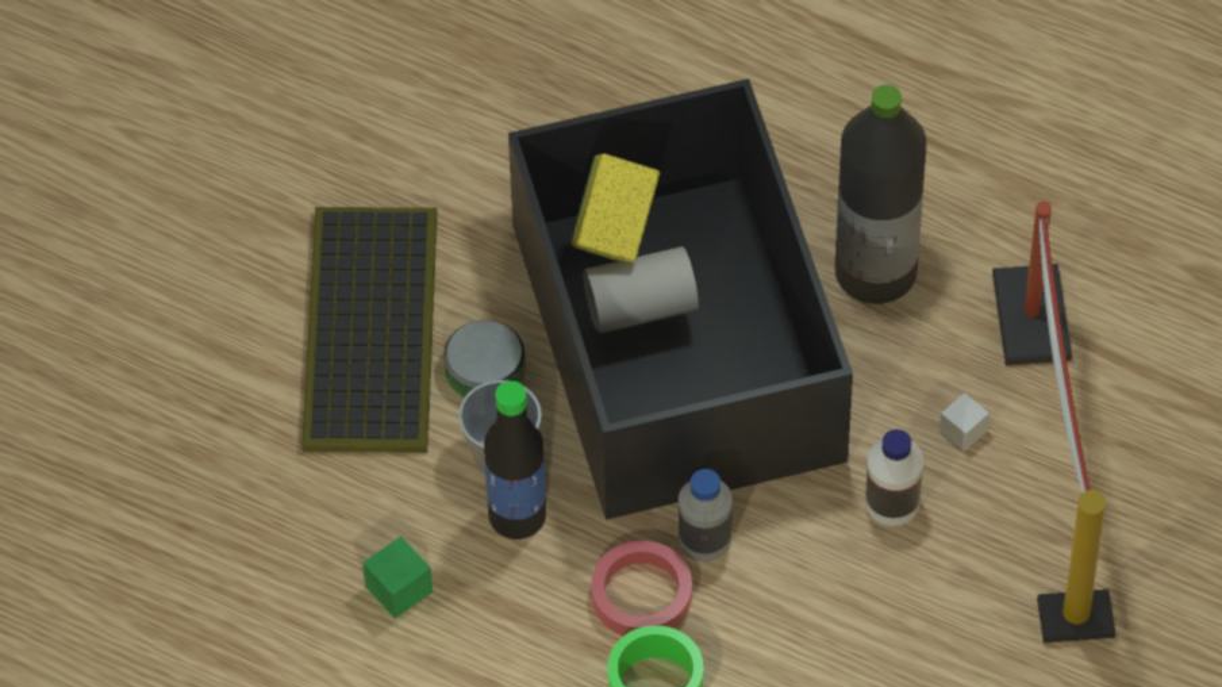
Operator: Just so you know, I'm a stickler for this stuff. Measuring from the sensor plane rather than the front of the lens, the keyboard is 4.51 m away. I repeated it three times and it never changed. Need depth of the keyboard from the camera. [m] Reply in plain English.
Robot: 4.51 m, as you mentioned.
